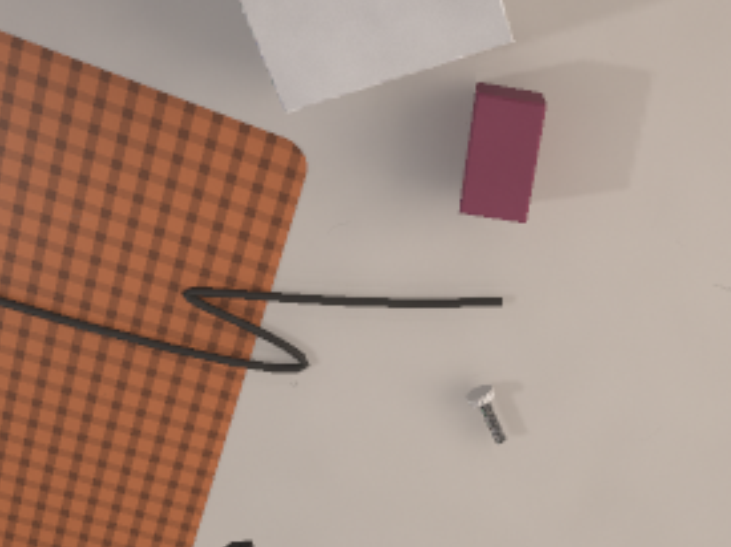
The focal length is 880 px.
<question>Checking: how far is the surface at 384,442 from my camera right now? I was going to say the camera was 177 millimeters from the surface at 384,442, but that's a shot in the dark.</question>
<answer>Around 451 millimeters</answer>
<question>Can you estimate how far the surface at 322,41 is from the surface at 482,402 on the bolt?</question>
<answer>Around 187 millimeters</answer>
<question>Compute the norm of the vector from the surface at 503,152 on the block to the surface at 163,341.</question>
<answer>Around 192 millimeters</answer>
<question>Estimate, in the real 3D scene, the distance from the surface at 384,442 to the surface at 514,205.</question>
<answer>Around 152 millimeters</answer>
